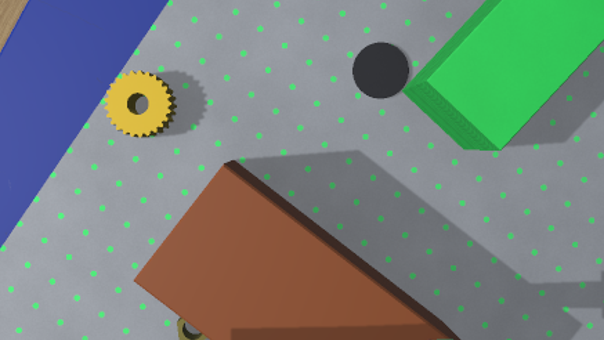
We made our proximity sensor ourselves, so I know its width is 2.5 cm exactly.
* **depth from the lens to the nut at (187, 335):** 22 cm
